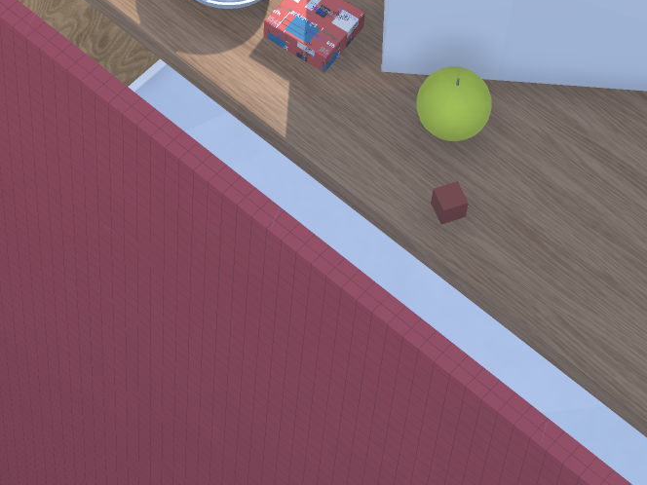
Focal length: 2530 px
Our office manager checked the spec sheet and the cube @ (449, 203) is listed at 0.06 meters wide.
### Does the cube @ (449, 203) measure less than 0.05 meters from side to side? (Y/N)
N.

